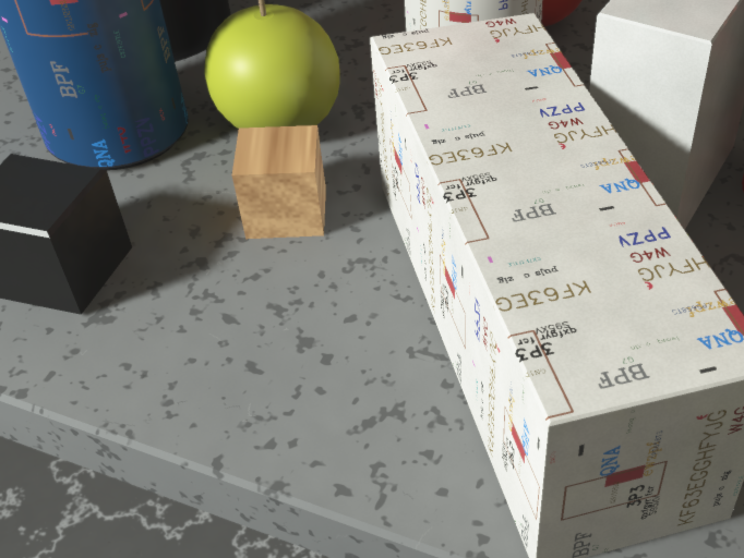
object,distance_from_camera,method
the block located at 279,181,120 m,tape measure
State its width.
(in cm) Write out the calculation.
120 m can't be right, so I'll go by the picture.
Depth ≈ 40.0 cm
Edge pixels: (234, 183), (324, 180)
Size in the image = √((324 − 234)² + (183 − 180)²) = 90 px
Focal length ≈ 980 px
Physical size = depth × size in the image ÷ focal length = 40.0 × 90 ÷ 980 = 3.7 cm
